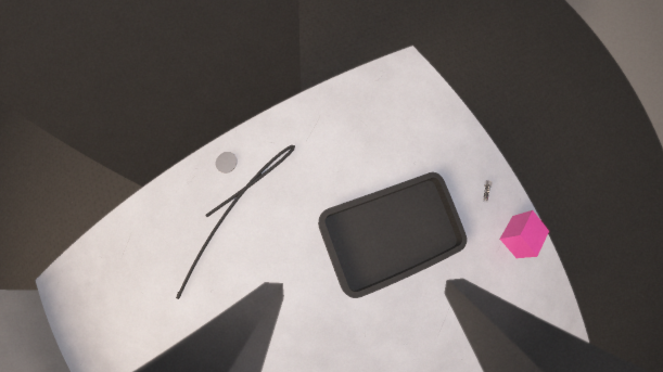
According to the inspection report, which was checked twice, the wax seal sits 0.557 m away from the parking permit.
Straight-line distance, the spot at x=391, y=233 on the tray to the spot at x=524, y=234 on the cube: 0.141 m.
